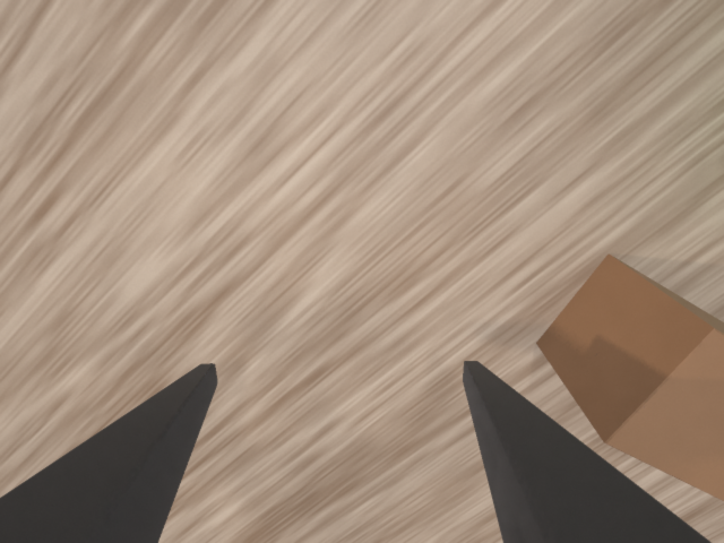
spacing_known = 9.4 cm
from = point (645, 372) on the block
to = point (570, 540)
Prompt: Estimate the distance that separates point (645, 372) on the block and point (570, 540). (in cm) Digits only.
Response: 9.4

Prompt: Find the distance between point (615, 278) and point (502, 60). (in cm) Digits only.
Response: 9.5

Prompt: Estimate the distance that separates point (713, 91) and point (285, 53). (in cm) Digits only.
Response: 15.8

